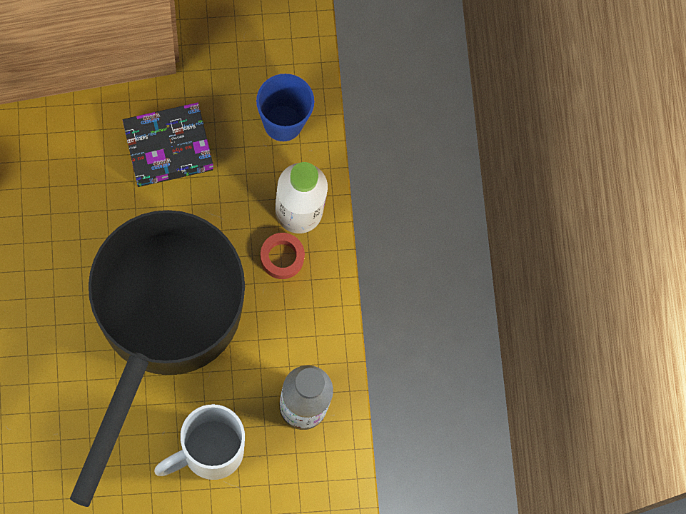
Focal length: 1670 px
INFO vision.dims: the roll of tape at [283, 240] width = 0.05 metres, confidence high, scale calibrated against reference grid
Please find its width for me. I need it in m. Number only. 0.05
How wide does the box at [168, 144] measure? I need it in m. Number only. 0.09
